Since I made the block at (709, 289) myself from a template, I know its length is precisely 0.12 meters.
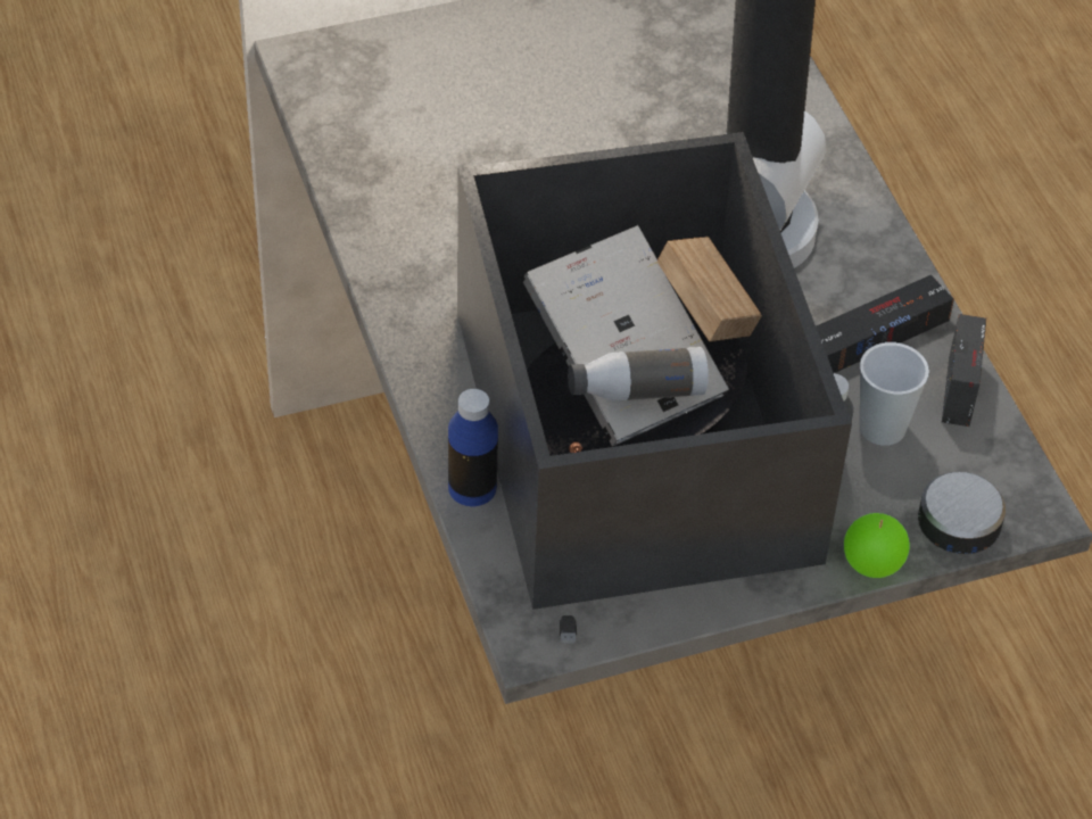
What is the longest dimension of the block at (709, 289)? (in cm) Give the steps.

Real span = 12.0 cm (your figure)
So the length is 12.0 cm.
